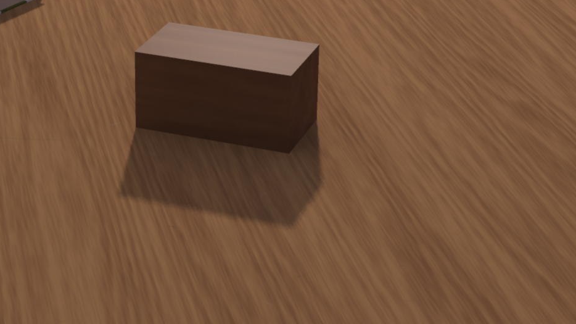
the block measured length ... 7.3 centimeters
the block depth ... 63.1 centimeters
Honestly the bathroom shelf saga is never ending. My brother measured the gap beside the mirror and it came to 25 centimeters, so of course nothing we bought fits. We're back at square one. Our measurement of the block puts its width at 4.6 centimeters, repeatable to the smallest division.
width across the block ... 4.6 centimeters
